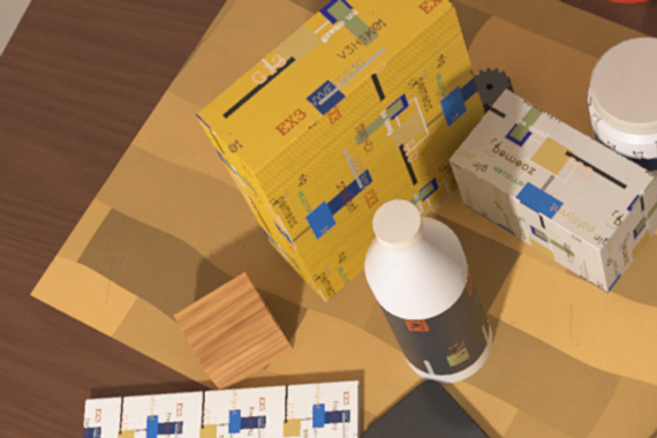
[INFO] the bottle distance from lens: 1120 mm.
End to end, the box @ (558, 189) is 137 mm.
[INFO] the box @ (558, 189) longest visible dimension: 137 mm.
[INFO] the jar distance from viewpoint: 1110 mm.
